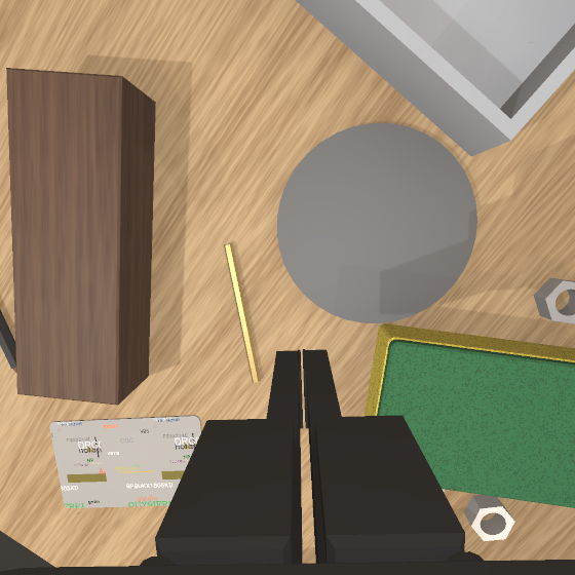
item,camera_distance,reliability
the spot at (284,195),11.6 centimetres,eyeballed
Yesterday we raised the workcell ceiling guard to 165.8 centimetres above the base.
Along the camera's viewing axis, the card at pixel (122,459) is 21.8 centimetres out.
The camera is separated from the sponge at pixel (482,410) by 16.8 centimetres.
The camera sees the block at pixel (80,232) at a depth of 16.3 centimetres.
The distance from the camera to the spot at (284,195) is 18.6 centimetres.
